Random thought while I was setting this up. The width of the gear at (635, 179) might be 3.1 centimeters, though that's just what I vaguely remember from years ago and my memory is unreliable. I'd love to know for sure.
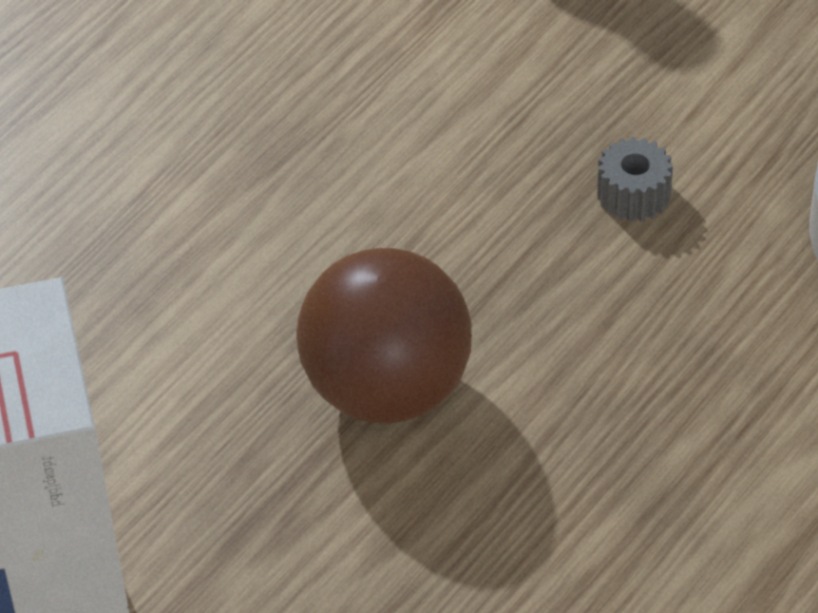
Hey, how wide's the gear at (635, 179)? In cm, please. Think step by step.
Distance: about 115.1 cm
Edge pixels: (597, 178), (671, 181)
Span in the image = sqrt((671 - 597)^2 + (181 - 178)^2) = 74 px
Focal length: about 2850 px
Real span = distance * span in the image / focal length = 115.1 * 74 / 2850 = 3.0 cm
